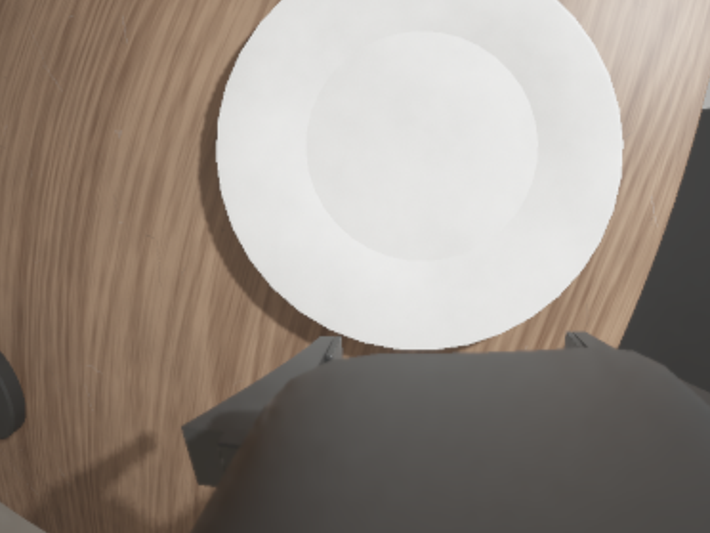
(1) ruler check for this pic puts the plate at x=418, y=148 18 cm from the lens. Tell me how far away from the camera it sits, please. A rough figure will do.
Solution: 18 cm.
